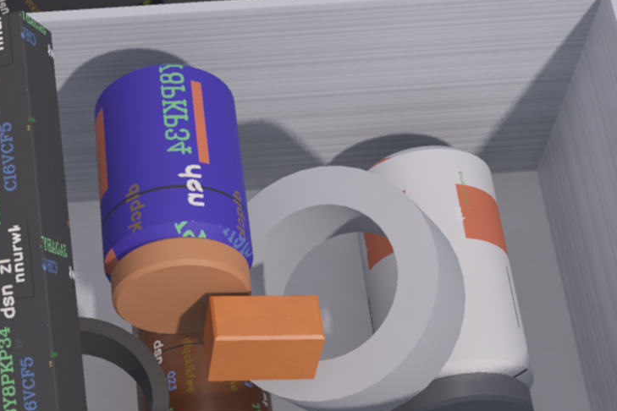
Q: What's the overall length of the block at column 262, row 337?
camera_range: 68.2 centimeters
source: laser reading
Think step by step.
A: Depth = 68.2 cm (given)
Edges: (203, 338), (324, 337)
Size in pixels = sqrt((324 - 203)**2 + (338 - 337)**2) = 121 px
Focal length ~ 1520 px
Actual size = depth * size in pixels / focal length = 68.2 * 121 / 1520 = 5.4 cm
